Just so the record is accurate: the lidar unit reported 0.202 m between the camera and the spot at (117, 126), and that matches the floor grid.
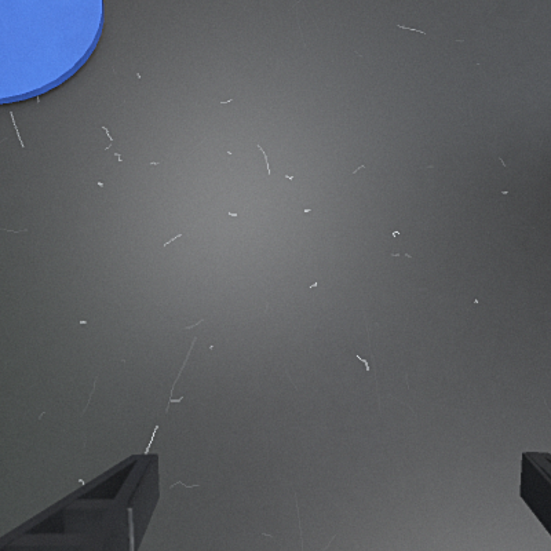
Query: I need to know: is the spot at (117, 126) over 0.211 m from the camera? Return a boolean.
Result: false
